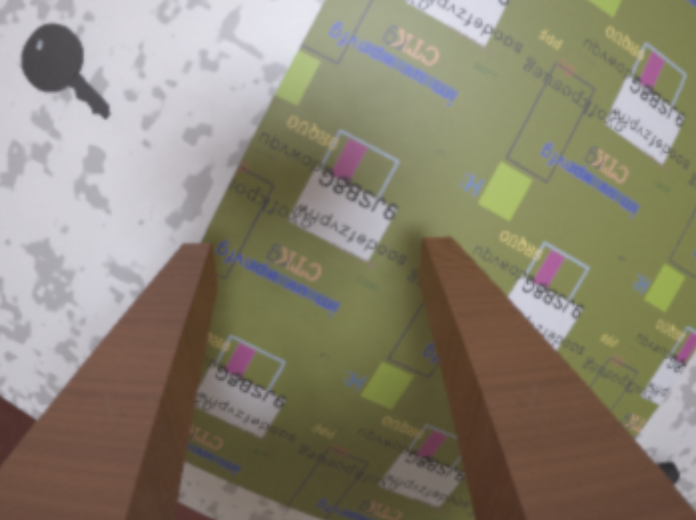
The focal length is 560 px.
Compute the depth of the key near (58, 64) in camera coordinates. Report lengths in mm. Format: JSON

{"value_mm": 163}

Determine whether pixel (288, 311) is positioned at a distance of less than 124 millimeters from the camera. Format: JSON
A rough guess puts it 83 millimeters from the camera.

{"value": false}

